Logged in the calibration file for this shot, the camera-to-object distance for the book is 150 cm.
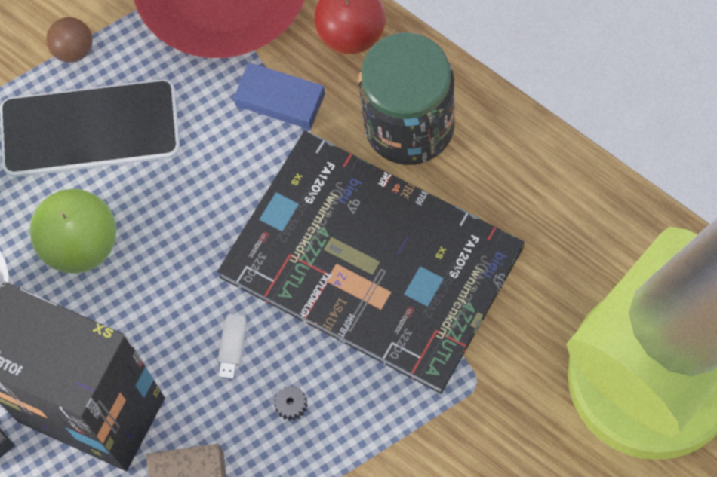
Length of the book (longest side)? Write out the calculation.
Distance = 150.0 cm (given)
Edges: (260, 201), (483, 318)
Apparent span = sqrt((483 - 260)^2 + (318 - 201)^2) = 252 px
Focal length: about 1790 px
Physical span = distance * apparent span / focal length = 150.0 * 252 / 1790 = 21.1 cm
